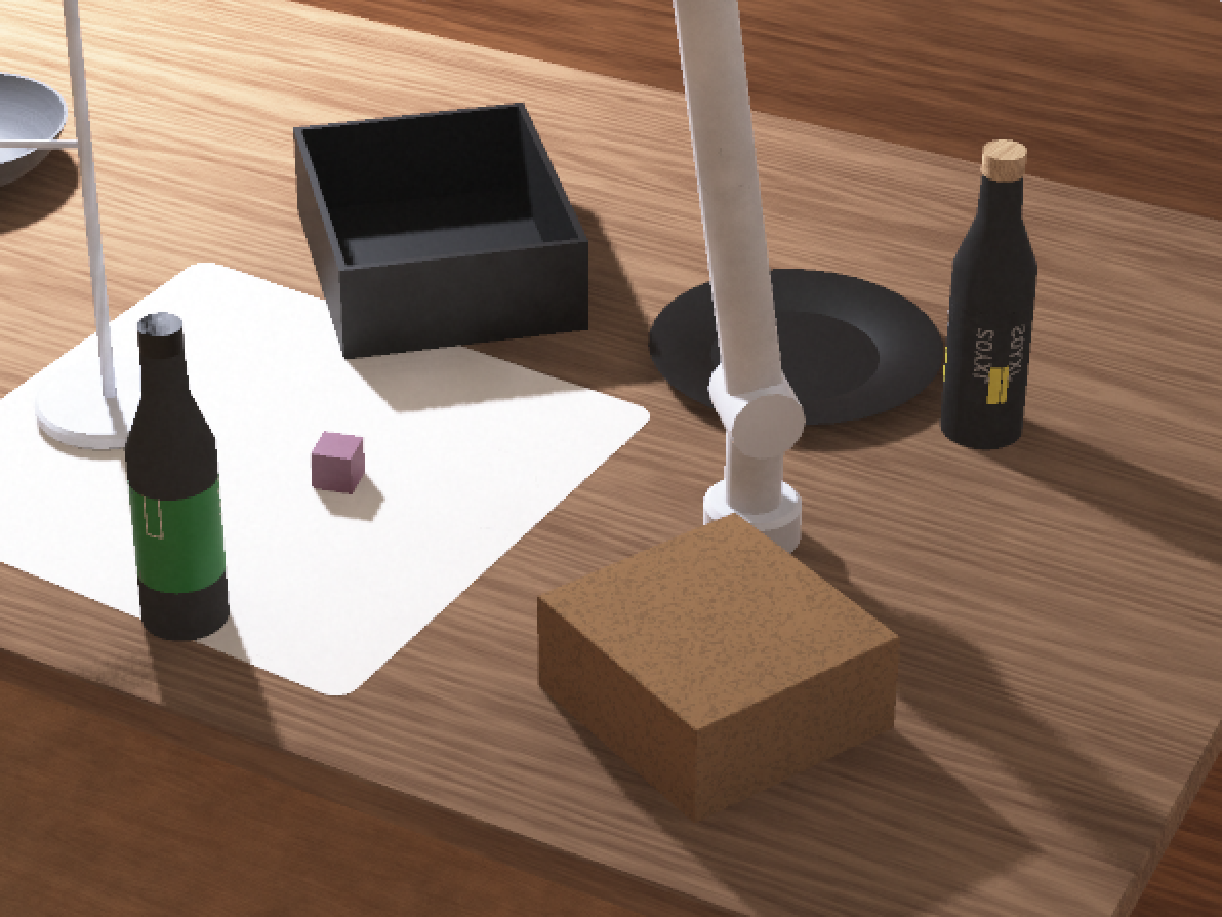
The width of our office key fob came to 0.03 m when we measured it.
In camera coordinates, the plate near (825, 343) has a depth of 2.32 m.
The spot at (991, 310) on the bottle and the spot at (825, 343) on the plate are 0.21 m apart.
